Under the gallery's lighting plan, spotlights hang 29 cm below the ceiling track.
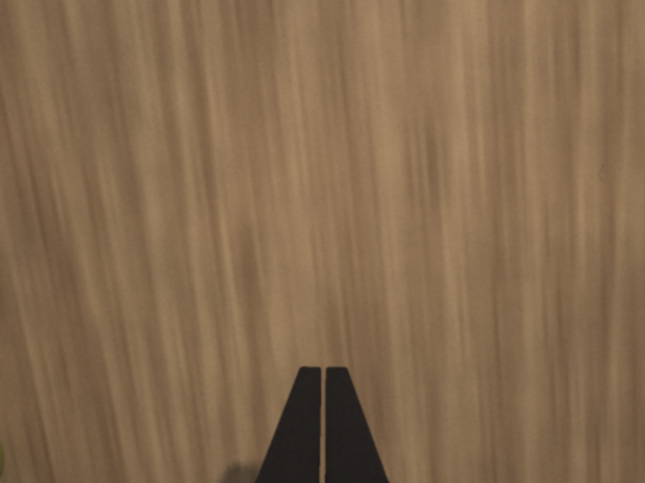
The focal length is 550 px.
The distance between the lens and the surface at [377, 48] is 19.7 cm.
